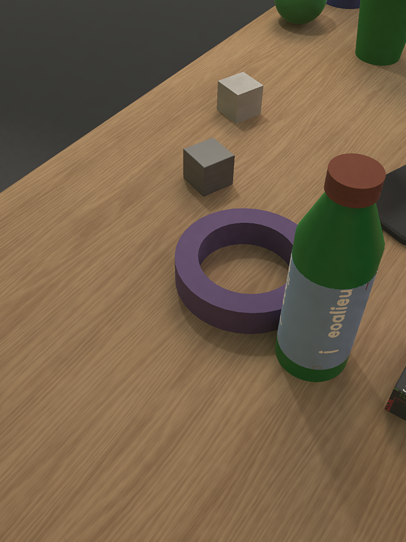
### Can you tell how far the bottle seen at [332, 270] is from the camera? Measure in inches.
roughly 13.4 in

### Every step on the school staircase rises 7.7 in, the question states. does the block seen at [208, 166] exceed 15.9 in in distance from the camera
yes

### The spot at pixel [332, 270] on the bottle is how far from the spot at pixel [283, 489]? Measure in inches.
roughly 5.3 in

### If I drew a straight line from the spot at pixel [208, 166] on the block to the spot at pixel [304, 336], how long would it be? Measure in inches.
roughly 7.9 in

